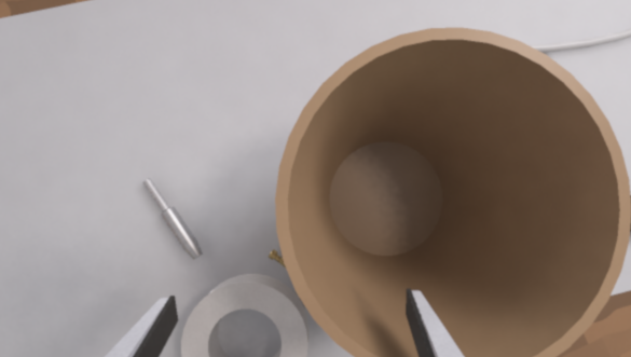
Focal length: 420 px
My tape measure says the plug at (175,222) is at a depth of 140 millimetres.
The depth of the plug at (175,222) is 140 millimetres.
